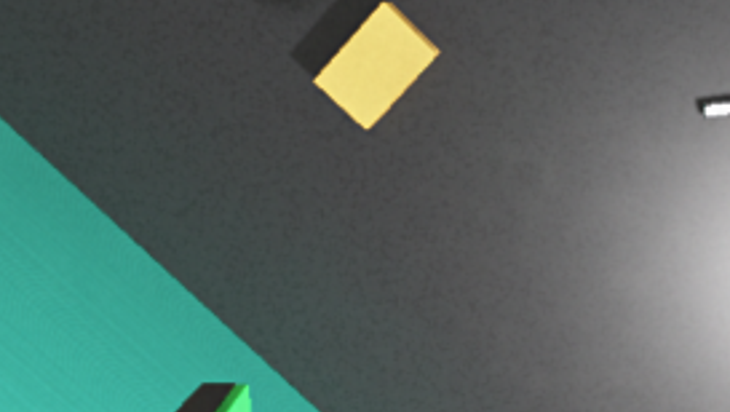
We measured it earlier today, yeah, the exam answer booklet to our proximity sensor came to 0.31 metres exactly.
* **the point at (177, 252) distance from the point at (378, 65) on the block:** 0.111 metres
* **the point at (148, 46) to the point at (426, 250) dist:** 0.123 metres
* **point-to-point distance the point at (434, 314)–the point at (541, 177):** 0.068 metres
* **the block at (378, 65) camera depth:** 0.277 metres
